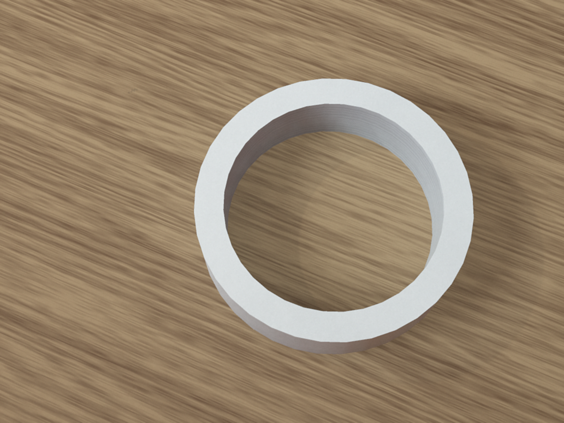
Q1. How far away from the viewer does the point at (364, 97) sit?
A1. 30.1 cm

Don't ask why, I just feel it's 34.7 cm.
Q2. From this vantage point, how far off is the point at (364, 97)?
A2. 30.1 cm

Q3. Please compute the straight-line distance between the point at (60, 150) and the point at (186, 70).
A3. 5.8 cm

